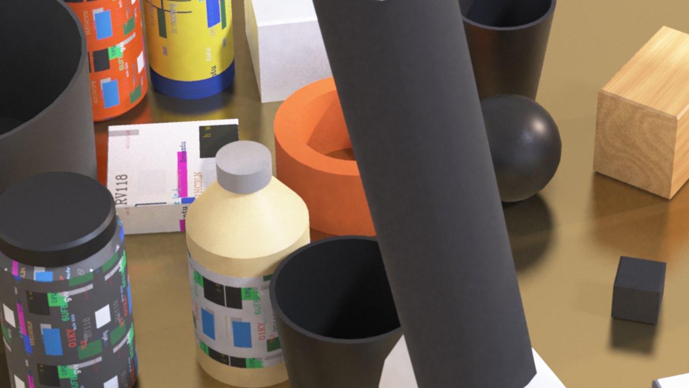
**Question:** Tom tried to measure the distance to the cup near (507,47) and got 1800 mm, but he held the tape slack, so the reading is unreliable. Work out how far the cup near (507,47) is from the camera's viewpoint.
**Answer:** 1353 mm

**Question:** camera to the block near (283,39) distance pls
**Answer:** 1390 mm

